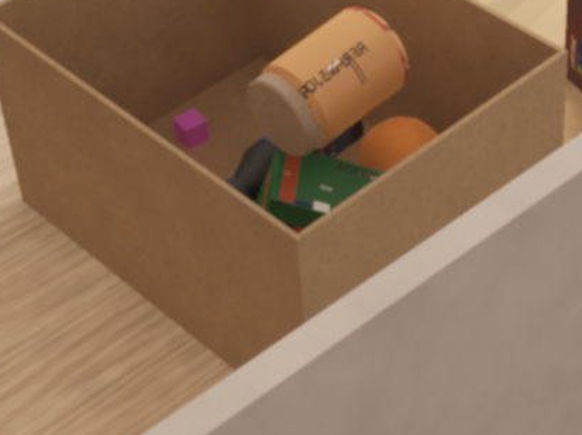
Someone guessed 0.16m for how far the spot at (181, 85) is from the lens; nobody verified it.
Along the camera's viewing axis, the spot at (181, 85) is 1.68m out.
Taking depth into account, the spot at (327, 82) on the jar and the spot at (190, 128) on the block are 0.3m apart.
